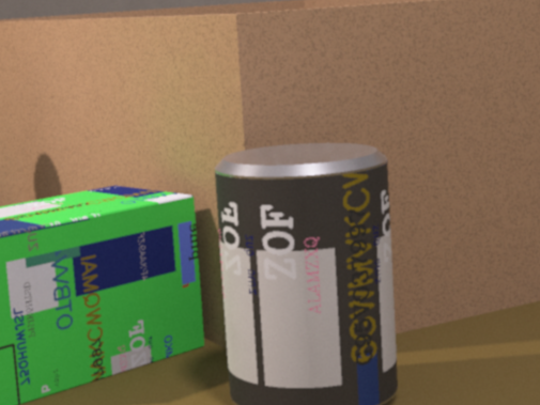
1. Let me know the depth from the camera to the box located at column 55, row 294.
Roughly 552mm
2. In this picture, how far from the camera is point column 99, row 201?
Roughly 602mm
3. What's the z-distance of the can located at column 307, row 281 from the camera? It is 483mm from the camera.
483mm
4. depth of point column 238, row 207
Roughly 489mm
